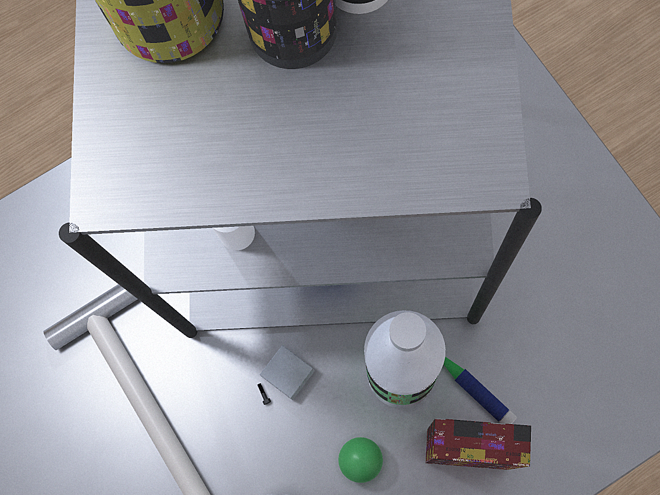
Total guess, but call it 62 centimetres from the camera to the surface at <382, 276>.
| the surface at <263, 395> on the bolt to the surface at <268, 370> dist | 3.1 centimetres |
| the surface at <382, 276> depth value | 86.4 centimetres |
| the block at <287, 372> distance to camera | 104.6 centimetres |
